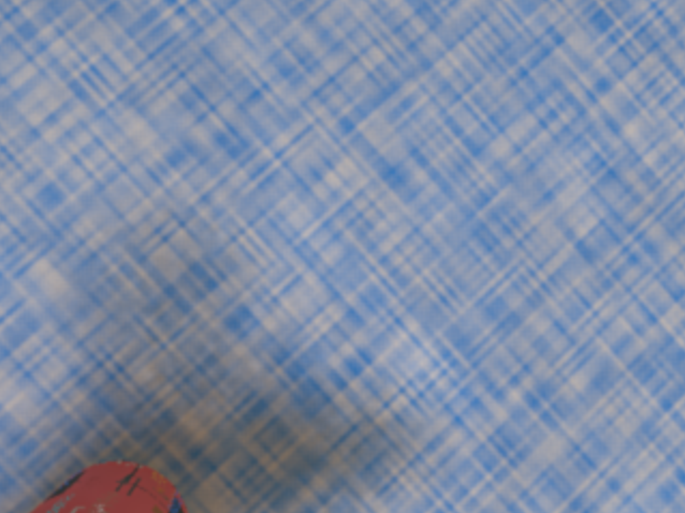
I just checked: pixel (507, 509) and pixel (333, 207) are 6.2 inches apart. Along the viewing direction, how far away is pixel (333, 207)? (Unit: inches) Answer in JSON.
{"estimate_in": 15.5}
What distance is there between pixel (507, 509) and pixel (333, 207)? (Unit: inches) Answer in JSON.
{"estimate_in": 6.2}
